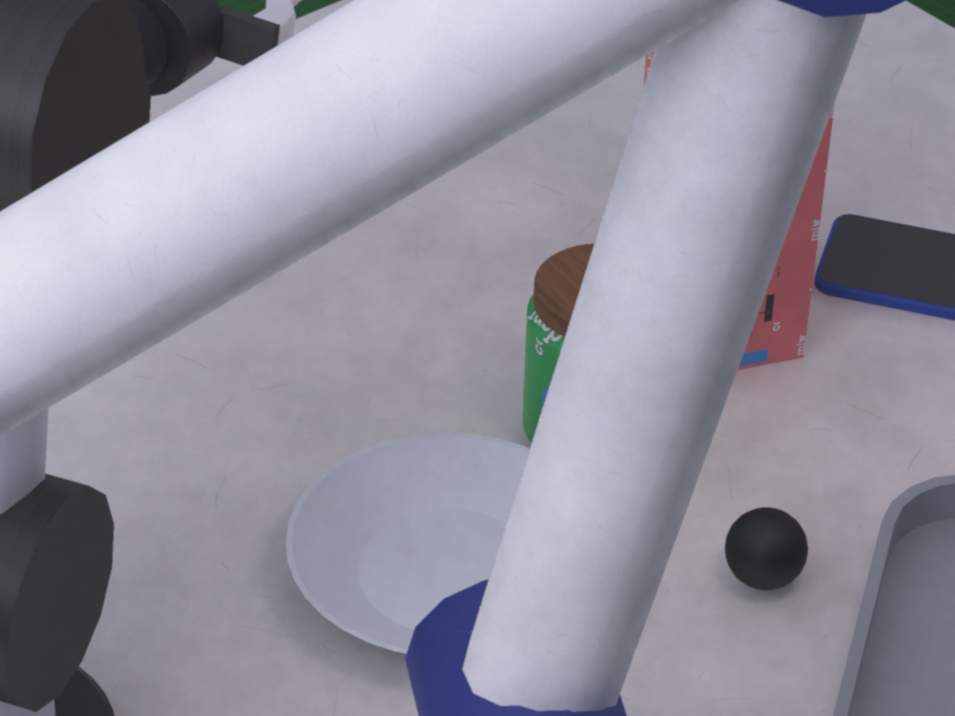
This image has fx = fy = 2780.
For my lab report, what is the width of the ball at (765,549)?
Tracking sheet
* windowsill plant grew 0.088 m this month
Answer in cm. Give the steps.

Distance ≈ 132.5 cm
Endpoints: (725, 548), (807, 548)
Apparent size = 807 - 725 = 82 px
Actual size = distance · apparent size / focal length = 132.5 · 82 / 2780 = 3.9 cm
